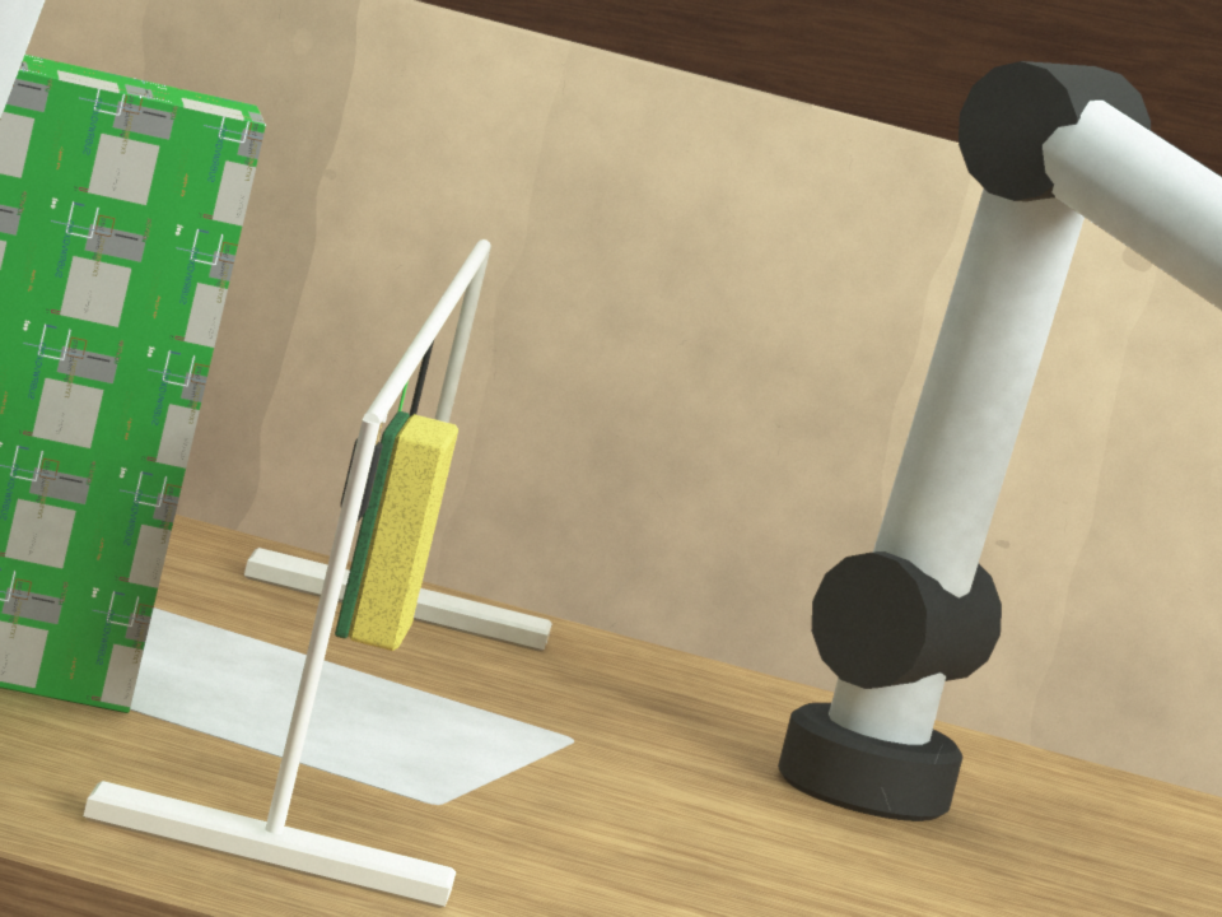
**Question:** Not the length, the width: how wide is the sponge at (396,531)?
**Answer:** 3 centimeters

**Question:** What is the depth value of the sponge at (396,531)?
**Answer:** 279 centimeters

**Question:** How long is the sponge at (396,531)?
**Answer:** 11 centimeters

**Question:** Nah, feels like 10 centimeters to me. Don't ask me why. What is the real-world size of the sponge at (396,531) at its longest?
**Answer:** 11 centimeters

